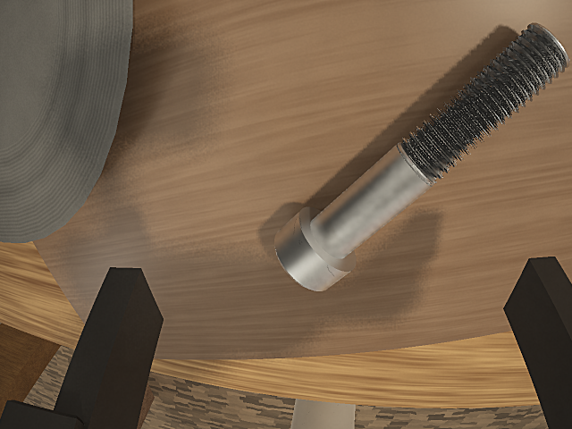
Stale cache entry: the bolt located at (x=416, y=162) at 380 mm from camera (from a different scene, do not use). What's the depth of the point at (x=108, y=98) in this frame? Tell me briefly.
I'd estimate 130 mm.
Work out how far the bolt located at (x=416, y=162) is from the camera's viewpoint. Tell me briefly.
Around 121 mm.
